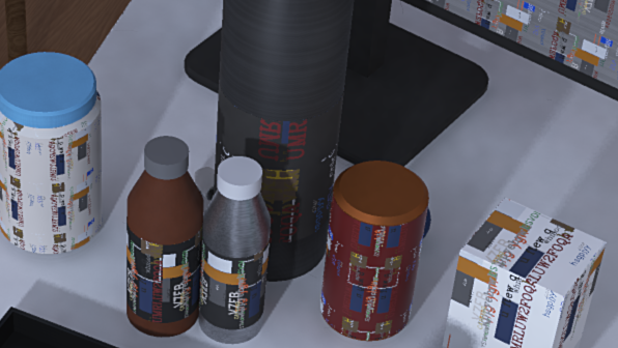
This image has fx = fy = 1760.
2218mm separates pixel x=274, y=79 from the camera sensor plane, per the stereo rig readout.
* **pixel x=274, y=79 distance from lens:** 2218mm
